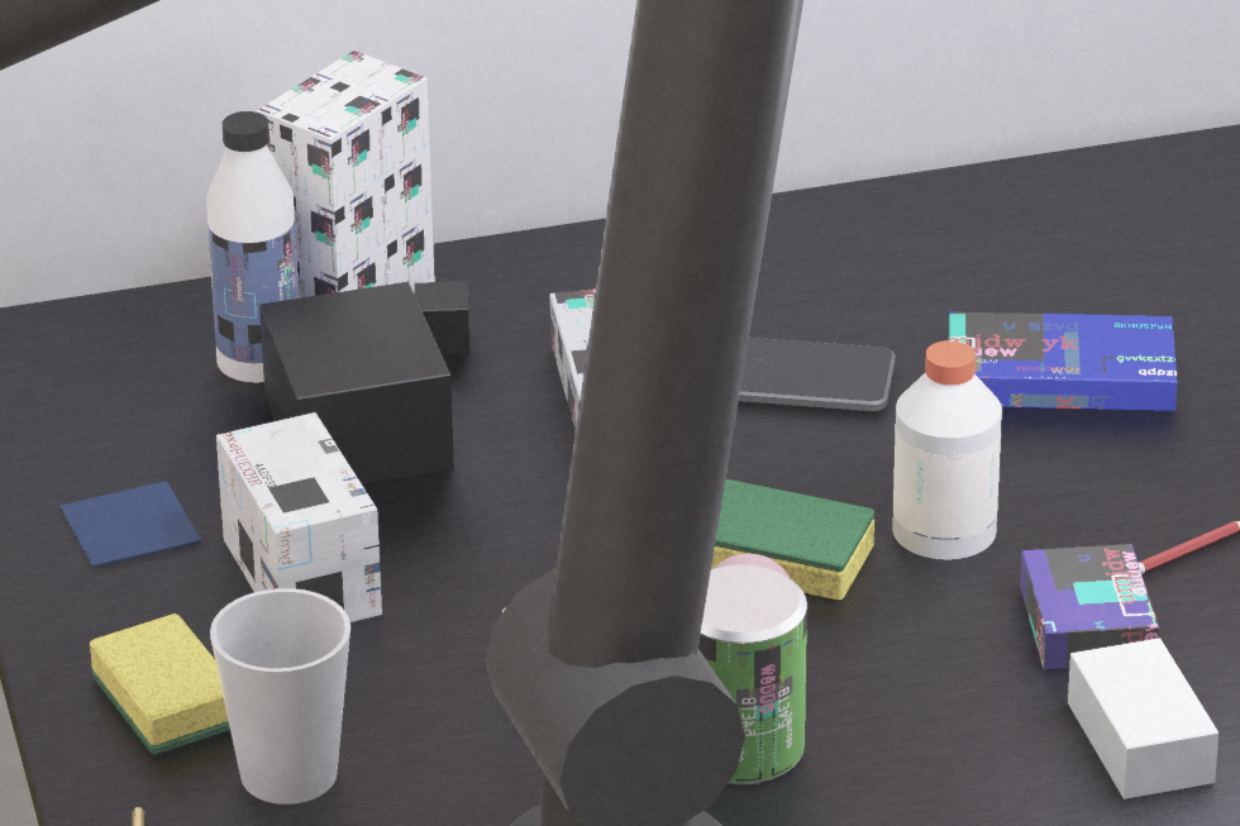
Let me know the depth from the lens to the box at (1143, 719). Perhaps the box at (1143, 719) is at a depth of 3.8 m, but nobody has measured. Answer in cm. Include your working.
Real size ≈ 6.6 cm
Edges: (1093, 746), (1191, 689)
Apparent size = √((1191 - 1093)² + (746 - 689)²) = 113 px
Focal length ≈ 4760 px
Distance = focal length · real size / apparent size = 4760 · 6.6 / 113 = 278.0 cm
